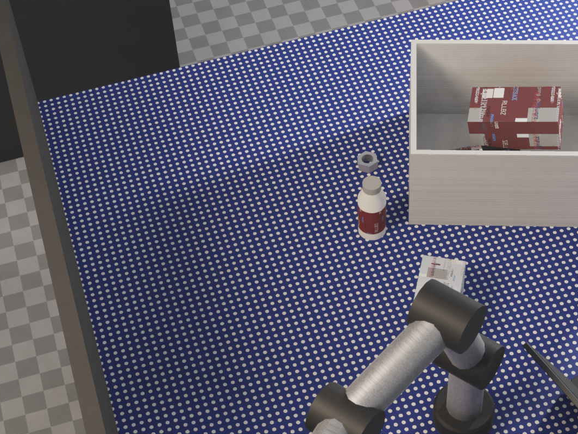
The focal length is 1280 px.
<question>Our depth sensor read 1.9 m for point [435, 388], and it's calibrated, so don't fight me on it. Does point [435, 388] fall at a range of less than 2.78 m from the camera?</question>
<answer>Yes.</answer>
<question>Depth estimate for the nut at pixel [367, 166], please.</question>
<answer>Approximately 2.17 m.</answer>
